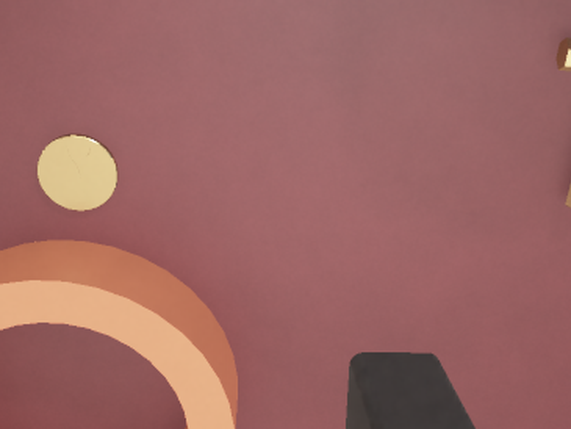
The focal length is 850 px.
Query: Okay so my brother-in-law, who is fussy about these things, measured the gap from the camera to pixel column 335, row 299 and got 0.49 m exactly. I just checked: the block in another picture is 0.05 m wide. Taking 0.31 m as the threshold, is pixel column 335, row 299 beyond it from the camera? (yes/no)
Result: Yes.
